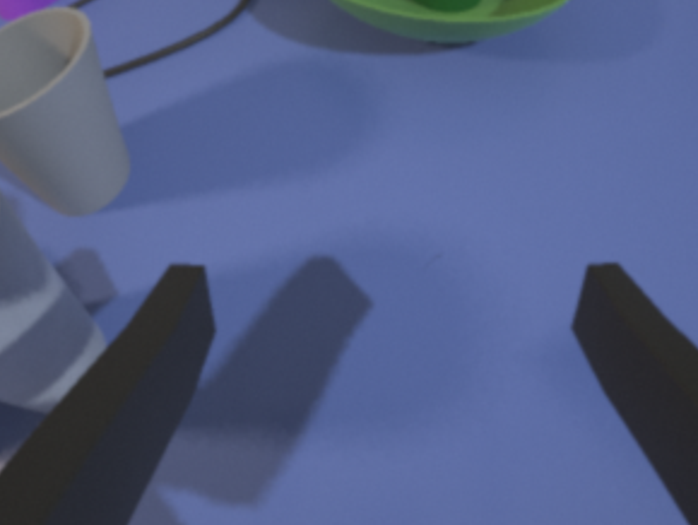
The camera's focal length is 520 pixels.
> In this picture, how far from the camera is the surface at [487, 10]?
293 millimeters.
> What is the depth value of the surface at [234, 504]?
175 millimeters.
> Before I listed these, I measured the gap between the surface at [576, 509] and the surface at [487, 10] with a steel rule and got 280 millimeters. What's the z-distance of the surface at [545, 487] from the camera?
173 millimeters.
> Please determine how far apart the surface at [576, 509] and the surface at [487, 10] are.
280 millimeters.
